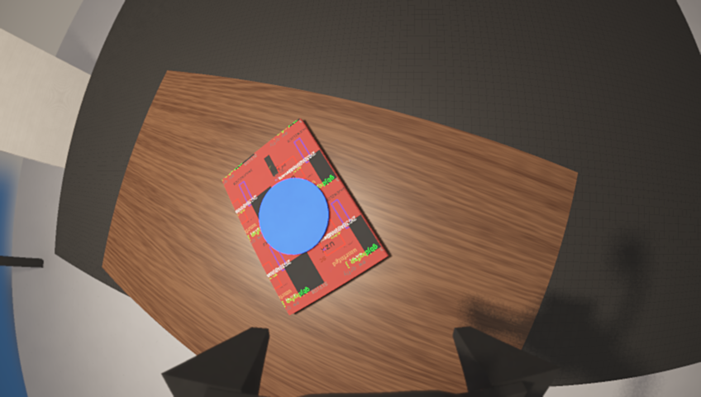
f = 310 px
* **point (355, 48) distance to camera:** 379mm
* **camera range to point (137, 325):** 1261mm
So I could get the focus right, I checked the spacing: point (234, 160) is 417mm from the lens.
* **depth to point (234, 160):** 417mm
